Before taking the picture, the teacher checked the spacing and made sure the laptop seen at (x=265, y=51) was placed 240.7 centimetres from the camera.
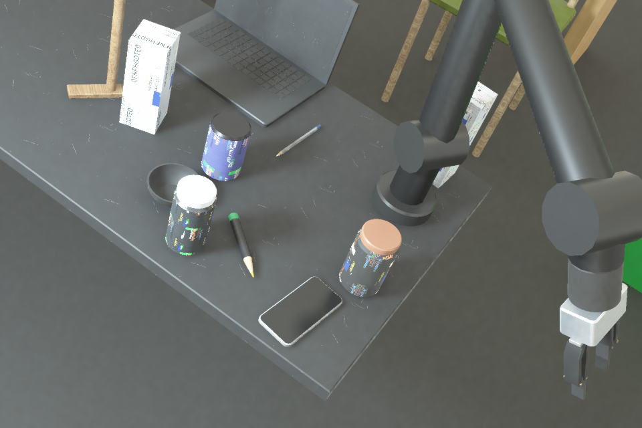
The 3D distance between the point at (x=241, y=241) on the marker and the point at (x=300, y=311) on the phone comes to 22.3 centimetres.
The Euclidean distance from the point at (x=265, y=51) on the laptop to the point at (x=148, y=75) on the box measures 56.1 centimetres.
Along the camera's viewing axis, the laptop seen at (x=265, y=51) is 240.7 centimetres out.
